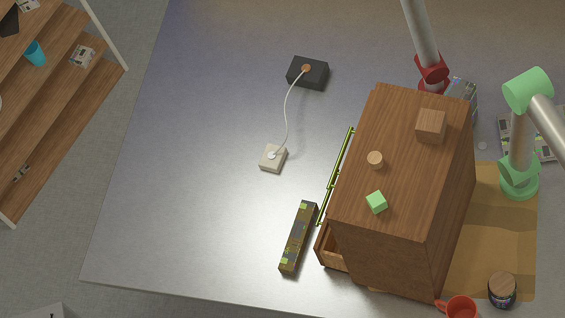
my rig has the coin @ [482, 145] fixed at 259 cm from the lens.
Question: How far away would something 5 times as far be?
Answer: 1295 cm

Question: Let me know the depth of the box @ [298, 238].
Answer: 254 cm

